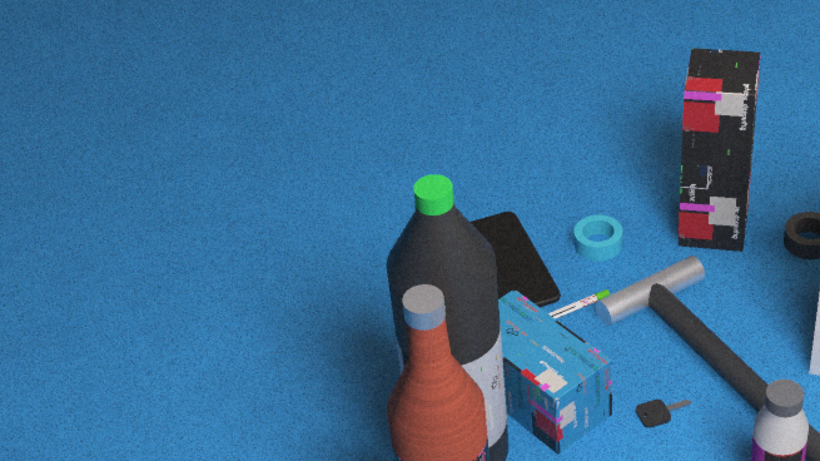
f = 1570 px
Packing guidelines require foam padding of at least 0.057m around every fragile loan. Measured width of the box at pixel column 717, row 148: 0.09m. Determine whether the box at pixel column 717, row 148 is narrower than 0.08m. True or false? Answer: false
